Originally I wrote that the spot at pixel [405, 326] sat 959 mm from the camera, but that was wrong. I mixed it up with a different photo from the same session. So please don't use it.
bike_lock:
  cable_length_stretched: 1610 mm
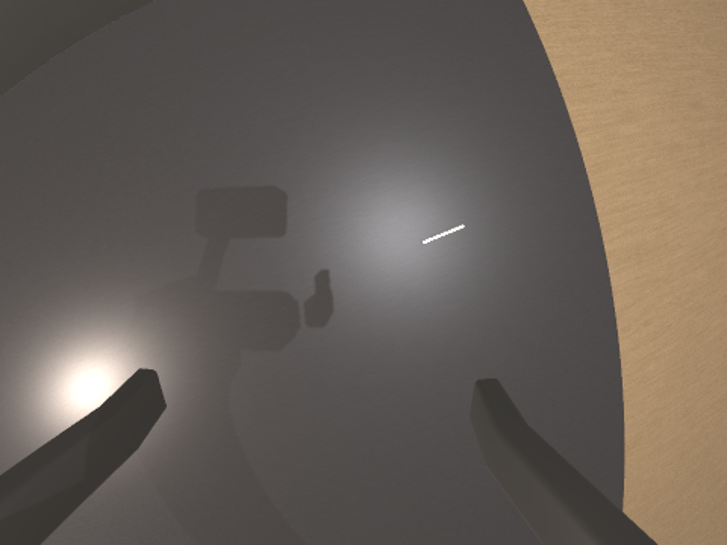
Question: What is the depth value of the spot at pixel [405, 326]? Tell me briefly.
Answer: I'd say 379 mm.

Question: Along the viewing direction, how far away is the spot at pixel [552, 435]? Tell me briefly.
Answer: That's 404 mm.

